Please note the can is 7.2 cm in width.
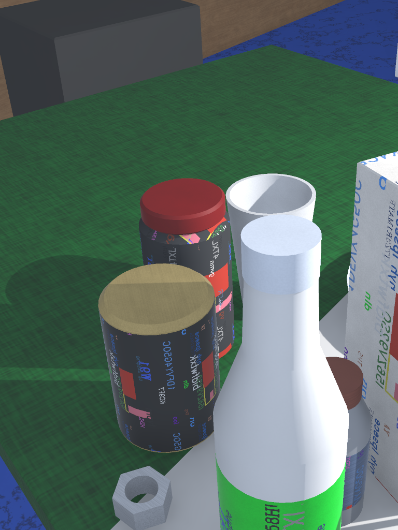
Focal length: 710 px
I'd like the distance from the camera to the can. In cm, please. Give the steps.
Physical span ≈ 7.2 cm (your figure)
Opposite edges: (107, 361), (218, 354)
Span in pixels = √((218 − 107)² + (361 − 354)²) = 111 px
Distance from the camera = focal length × physical span / span in pixels = 710 × 7.2 / 111 = 46.1 cm
